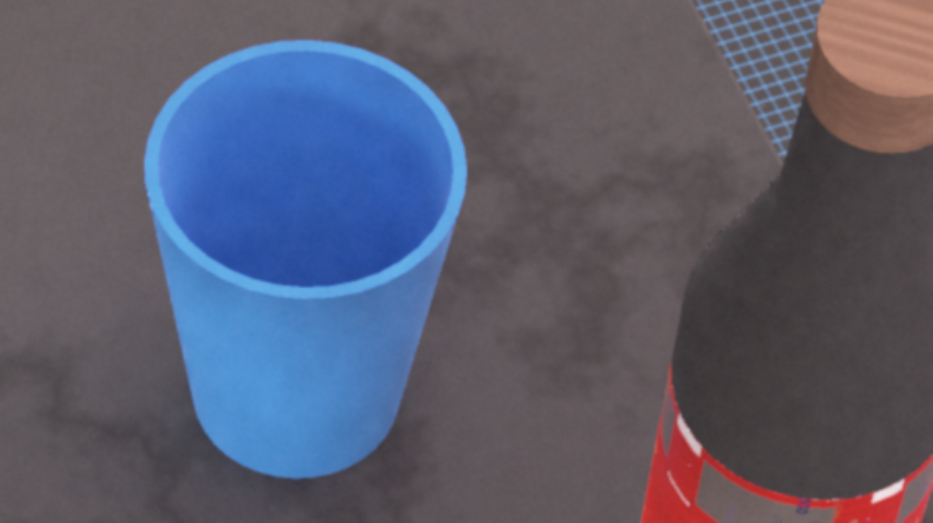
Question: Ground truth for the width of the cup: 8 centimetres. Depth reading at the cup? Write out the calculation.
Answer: Actual span ≈ 8.0 cm (given)
Endpoints: (151, 212), (431, 297)
Span in the image = √((431 - 151)² + (297 - 212)²) = 293 px
Focal length ≈ 3870 px
Depth = focal length × actual span / span in the image = 3870 × 8.0 / 293 = 105.7 cm
